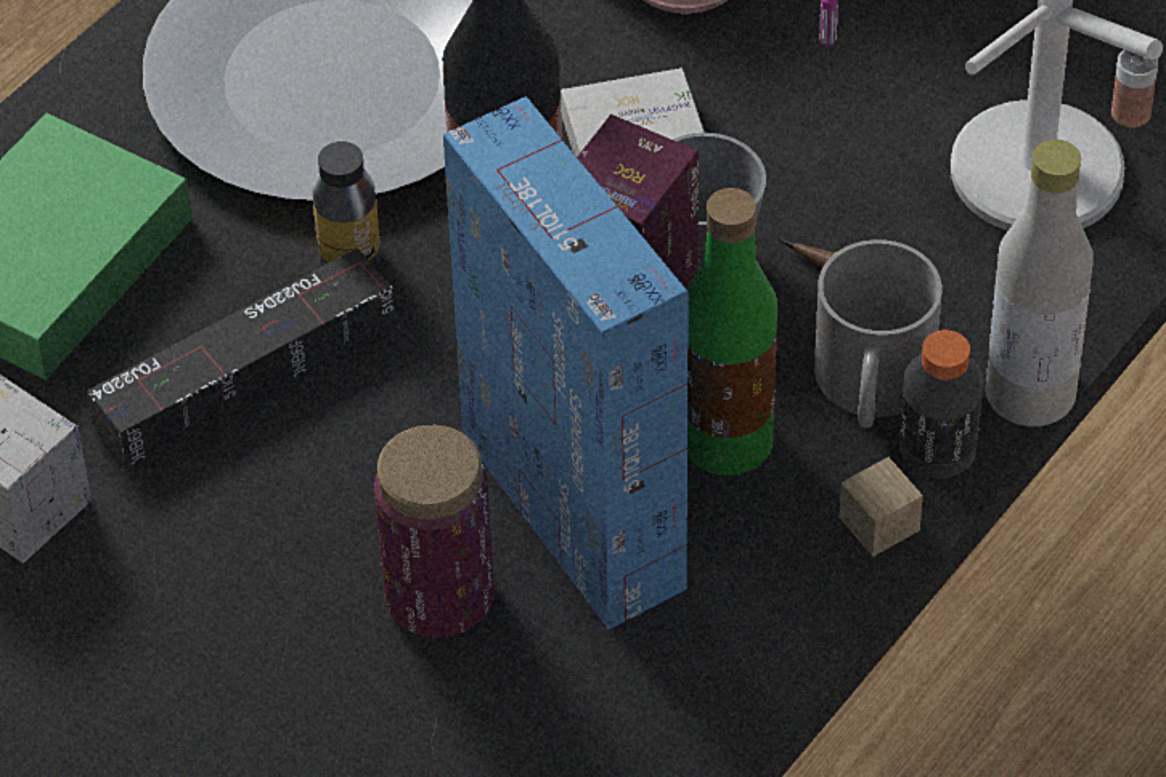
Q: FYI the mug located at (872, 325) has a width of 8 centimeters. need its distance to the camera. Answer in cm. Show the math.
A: Actual size ~ 8.0 cm, as given
Endpoints: (816, 331), (926, 336)
Size in pixels = sqrt((926 - 816)**2 + (336 - 331)**2) = 110 px
Focal length ~ 3770 px
Distance = focal length * actual size / size in pixels = 3770 * 8.0 / 110 = 274.2 cm
